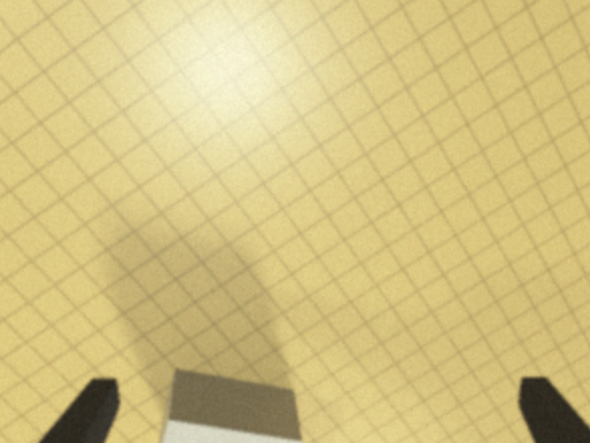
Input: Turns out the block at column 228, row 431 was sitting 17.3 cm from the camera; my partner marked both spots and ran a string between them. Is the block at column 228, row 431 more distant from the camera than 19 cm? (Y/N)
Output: N
